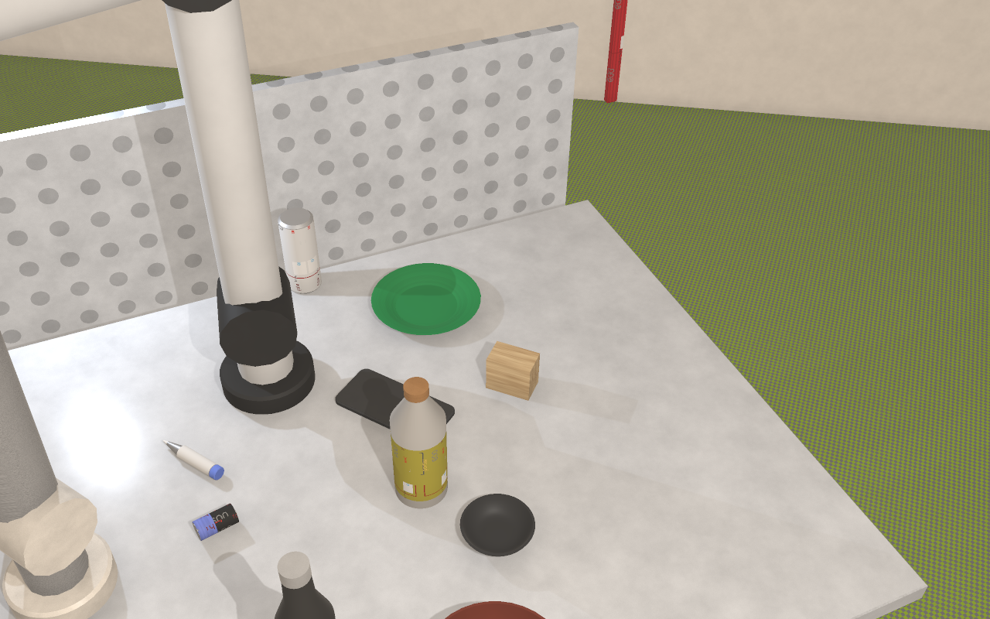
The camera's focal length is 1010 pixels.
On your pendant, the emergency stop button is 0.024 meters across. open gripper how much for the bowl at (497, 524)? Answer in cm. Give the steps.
Depth ≈ 124.5 cm
Edges: (460, 524), (534, 524)
Size in pixels = 534 − 460 = 74 px
Real size = depth × size in pixels ÷ focal length = 124.5 × 74 ÷ 1010 = 9.1 cm
